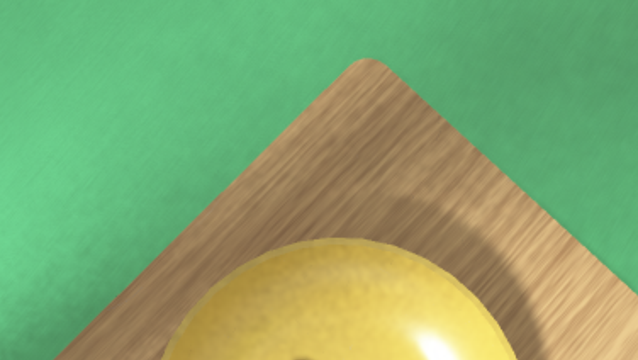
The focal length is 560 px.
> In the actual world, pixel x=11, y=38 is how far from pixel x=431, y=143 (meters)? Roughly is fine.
Looks like 0.22 m.
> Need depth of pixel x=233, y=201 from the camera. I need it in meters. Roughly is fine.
I'd say 0.27 m.
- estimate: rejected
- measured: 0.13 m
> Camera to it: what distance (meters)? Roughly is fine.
That's given as 0.13 m.
